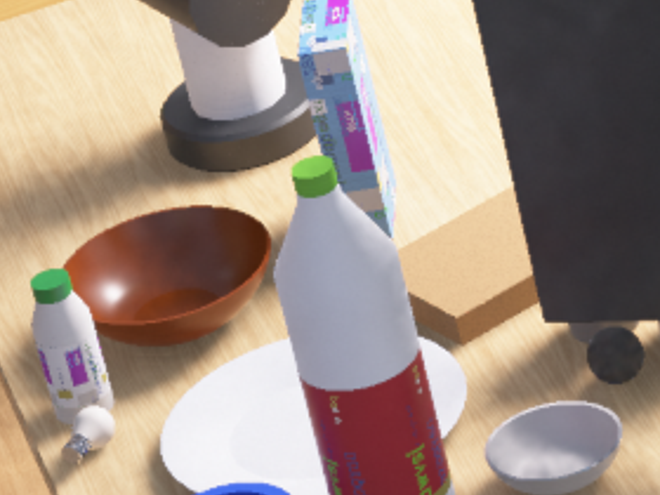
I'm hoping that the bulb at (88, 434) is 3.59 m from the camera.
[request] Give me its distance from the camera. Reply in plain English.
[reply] Roughly 3.97 m.
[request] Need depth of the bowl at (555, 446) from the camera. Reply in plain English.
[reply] Depth: 3.85 m.
